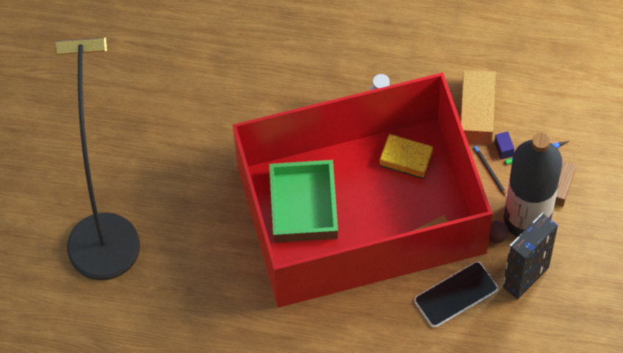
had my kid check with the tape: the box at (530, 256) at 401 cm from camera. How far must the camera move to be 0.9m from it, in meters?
3.11m
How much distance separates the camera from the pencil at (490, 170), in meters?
About 4.32m
